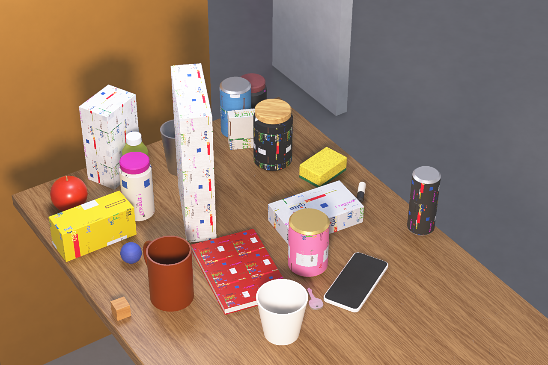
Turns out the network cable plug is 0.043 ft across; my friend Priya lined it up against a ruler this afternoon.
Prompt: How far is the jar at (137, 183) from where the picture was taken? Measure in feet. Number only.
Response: 6.8

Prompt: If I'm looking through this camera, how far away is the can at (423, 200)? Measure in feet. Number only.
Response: 6.8

